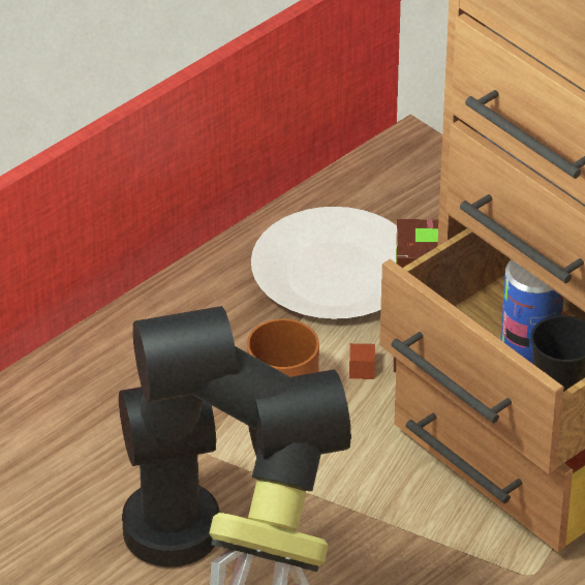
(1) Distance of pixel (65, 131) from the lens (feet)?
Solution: About 15.9 feet.
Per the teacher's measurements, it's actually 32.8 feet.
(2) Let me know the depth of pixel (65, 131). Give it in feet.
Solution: 32.8 feet.
